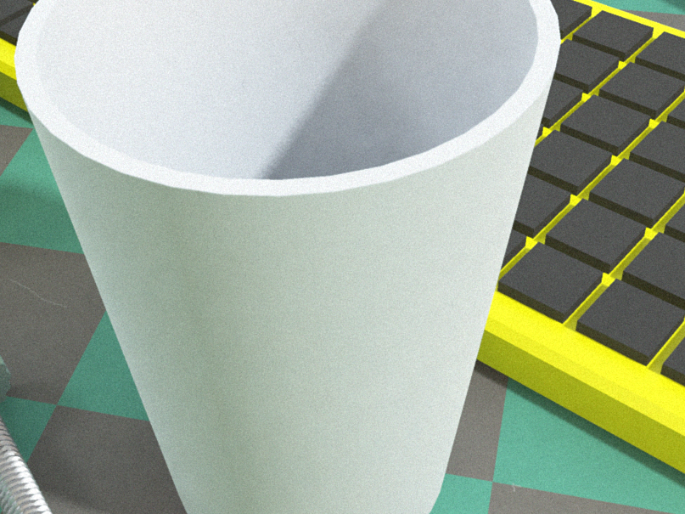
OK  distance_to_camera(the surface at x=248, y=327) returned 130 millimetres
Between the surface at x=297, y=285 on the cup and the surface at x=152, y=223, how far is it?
17 millimetres
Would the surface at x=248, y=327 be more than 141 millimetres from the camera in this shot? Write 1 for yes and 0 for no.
0
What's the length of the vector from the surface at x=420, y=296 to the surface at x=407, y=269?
6 millimetres
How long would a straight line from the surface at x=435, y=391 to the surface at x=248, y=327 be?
33 millimetres
